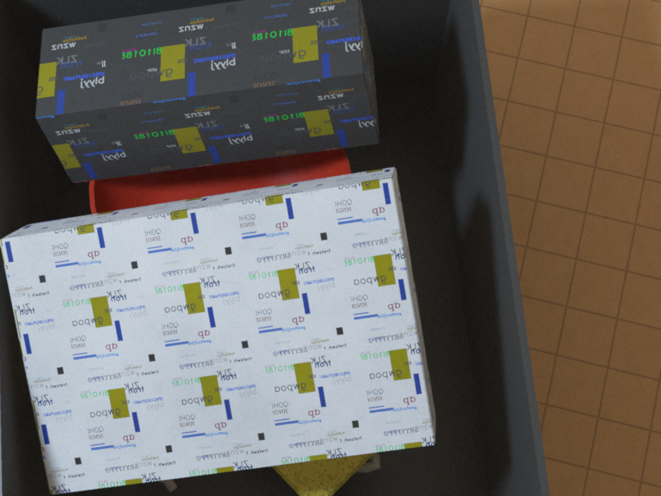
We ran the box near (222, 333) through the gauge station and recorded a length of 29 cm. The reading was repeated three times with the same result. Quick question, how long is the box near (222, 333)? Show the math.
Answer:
Actual size ≈ 29.0 cm (your figure)
There's nothing to calculate: the length is 29.0 cm.
